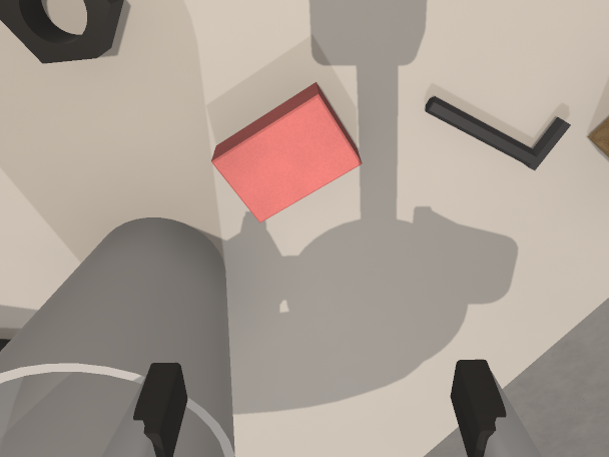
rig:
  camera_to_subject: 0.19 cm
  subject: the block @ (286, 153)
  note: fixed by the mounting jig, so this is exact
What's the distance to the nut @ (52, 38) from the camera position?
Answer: Close to 0.173 meters.
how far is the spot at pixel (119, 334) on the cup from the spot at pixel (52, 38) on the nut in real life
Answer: Roughly 0.103 meters.
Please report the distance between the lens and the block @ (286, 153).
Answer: About 0.192 meters, going by the photo. Is 0.19 cm a typo?
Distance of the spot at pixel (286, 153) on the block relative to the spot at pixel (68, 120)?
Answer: roughly 0.087 meters
